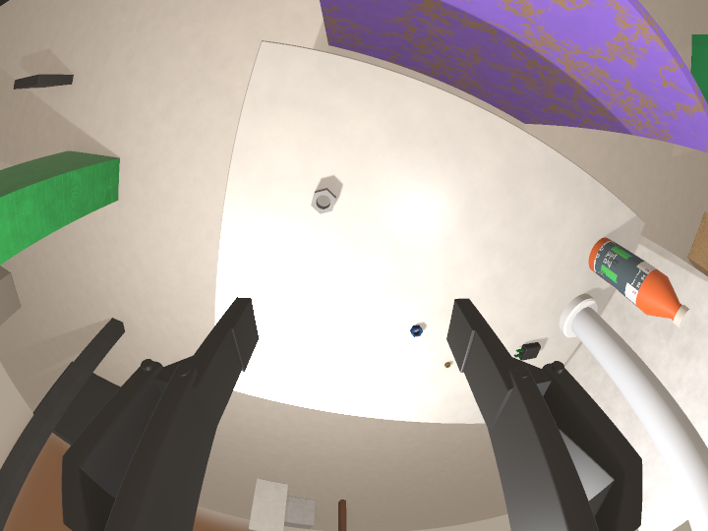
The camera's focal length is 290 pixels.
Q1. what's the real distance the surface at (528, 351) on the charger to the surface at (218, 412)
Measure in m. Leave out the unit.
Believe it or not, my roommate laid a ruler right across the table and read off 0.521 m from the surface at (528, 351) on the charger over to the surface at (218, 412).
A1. 0.521

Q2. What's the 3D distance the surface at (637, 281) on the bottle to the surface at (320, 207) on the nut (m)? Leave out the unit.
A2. 0.459

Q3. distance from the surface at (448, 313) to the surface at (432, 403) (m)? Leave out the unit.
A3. 0.226

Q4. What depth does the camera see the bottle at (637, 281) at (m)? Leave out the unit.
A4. 0.269

